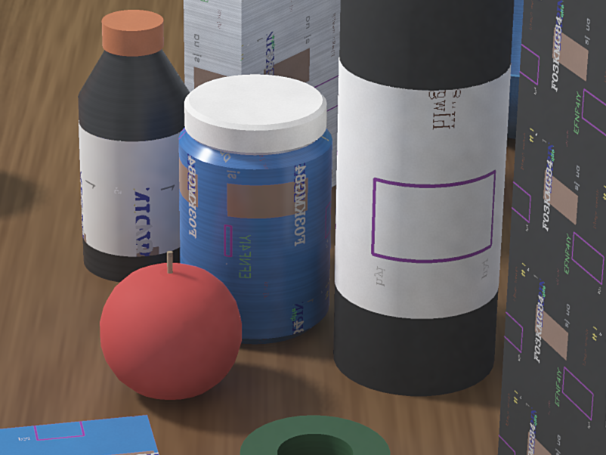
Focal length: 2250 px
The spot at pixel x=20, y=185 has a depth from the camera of 123.3 cm.
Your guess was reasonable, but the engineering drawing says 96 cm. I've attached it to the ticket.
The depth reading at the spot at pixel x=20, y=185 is 96 cm.
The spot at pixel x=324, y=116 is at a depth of 81.3 cm.
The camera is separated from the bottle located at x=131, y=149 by 85.3 cm.
